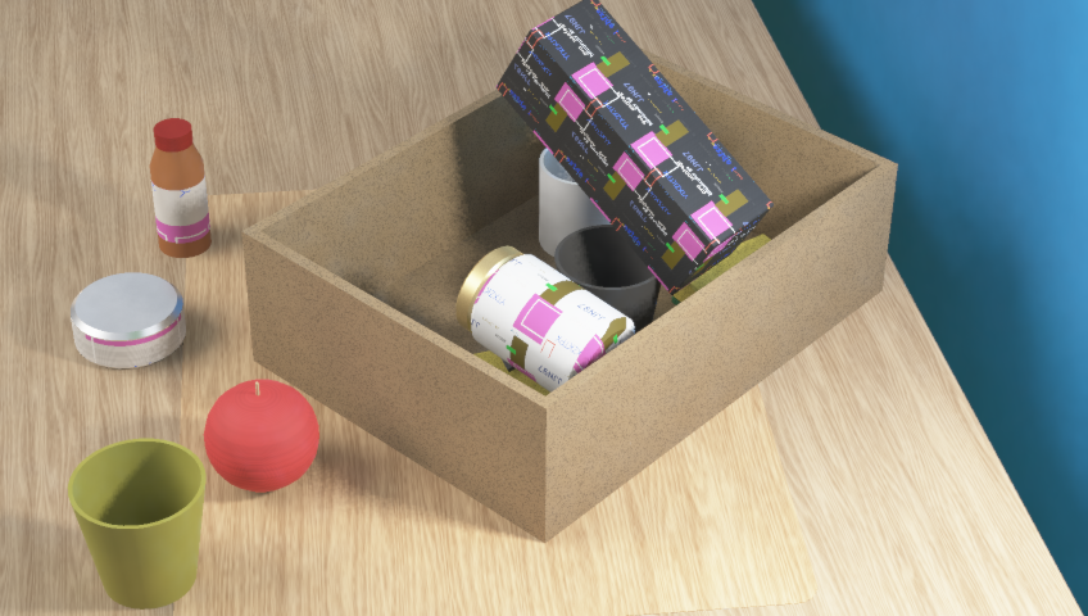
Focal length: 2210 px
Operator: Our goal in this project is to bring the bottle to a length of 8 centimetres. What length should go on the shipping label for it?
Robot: 12 centimetres.
